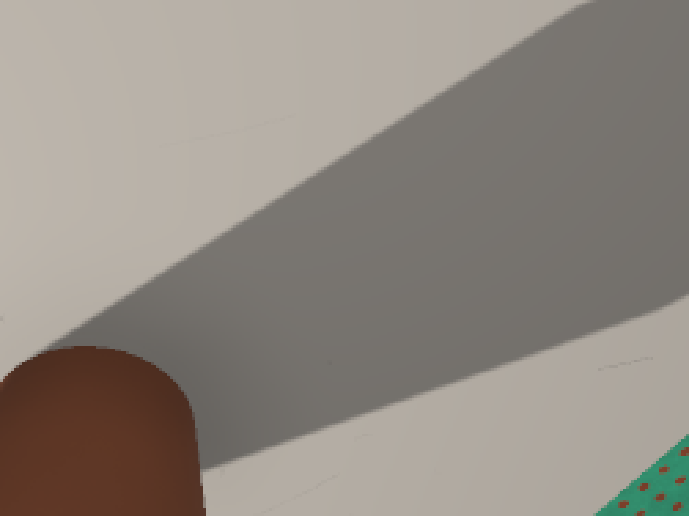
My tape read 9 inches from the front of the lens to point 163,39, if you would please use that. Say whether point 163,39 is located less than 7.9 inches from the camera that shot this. No.
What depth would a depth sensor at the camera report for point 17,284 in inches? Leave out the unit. 10.2
